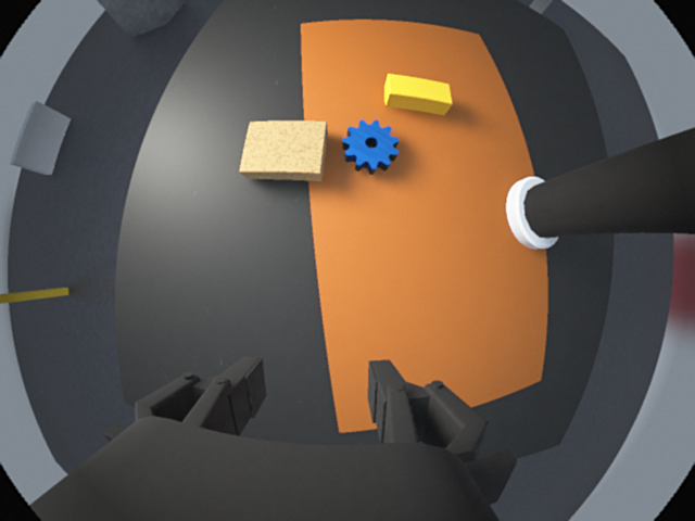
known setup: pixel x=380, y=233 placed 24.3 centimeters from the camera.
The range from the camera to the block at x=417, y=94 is 21.7 centimeters.
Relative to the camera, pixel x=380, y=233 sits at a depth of 24.3 centimeters.
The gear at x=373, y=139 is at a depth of 23 centimeters.
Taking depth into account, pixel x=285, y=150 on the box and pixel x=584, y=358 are 52.2 centimeters apart.
